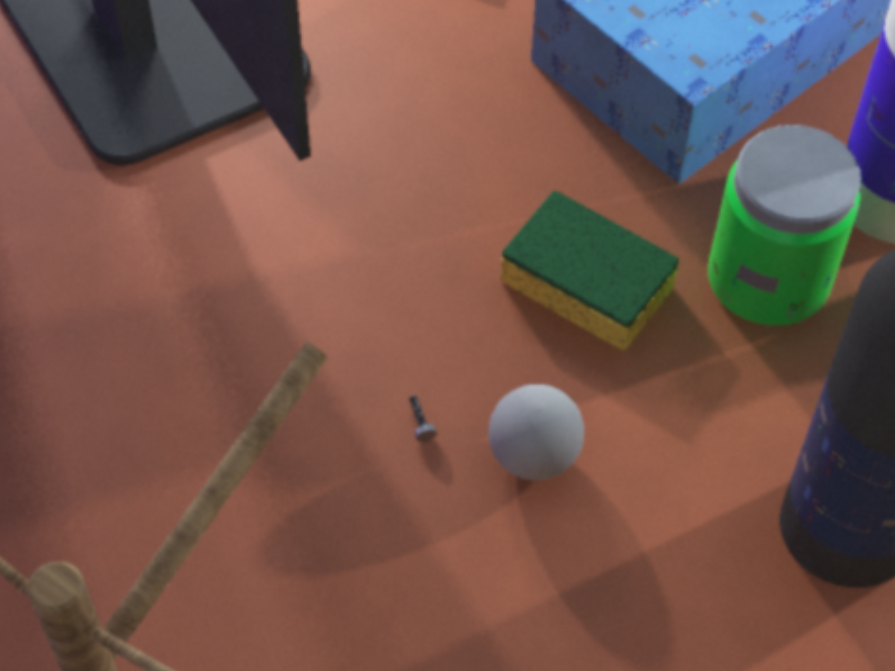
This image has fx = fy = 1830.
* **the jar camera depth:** 112.3cm
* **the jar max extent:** 12.8cm
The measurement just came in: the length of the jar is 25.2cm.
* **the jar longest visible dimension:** 25.2cm
